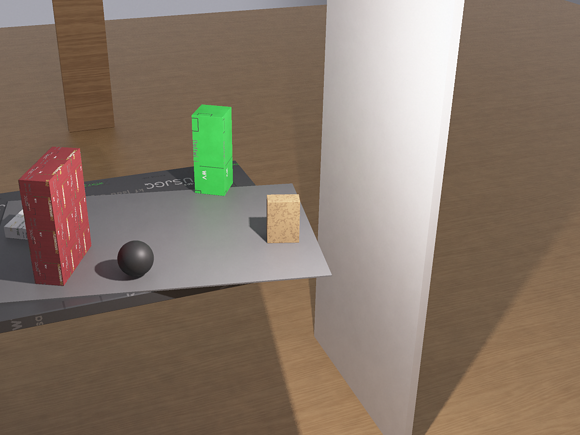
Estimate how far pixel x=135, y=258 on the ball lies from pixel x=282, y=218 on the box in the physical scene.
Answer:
That's roughly 0.31 m.
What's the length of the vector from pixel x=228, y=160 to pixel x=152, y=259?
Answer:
Straight line: 0.4 m.
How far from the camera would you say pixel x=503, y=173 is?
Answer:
Roughly 3.37 m.
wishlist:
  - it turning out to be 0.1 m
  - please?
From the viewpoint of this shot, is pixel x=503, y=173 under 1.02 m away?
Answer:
No.
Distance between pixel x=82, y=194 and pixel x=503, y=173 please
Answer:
Close to 2.34 m.
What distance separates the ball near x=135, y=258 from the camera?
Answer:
Approximately 1.38 m.
